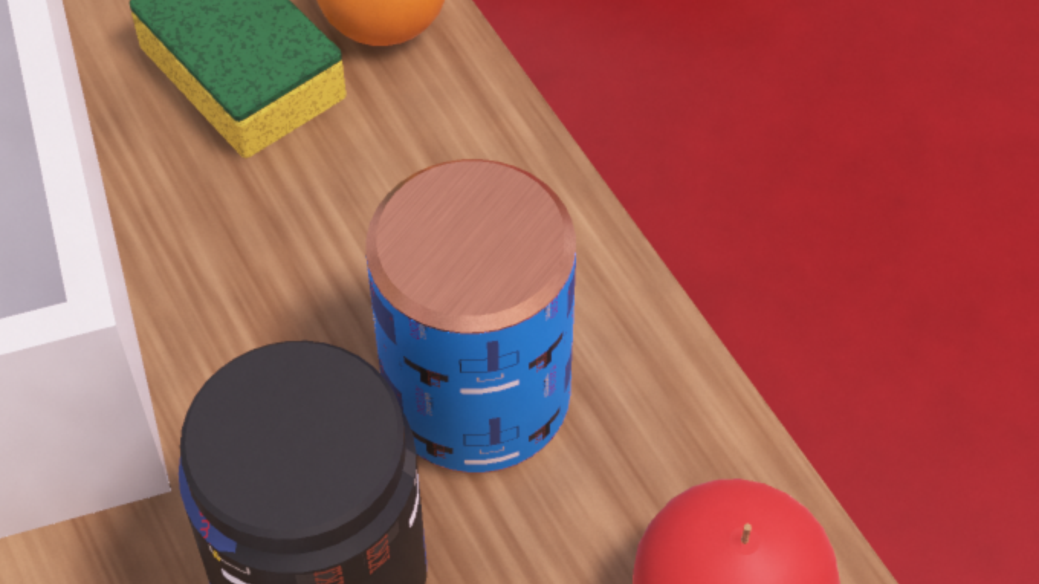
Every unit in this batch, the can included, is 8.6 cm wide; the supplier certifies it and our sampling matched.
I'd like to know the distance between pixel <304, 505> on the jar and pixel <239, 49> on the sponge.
I get 33.6 cm.
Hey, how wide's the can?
8.6 cm
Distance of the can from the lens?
That's 76.2 cm.
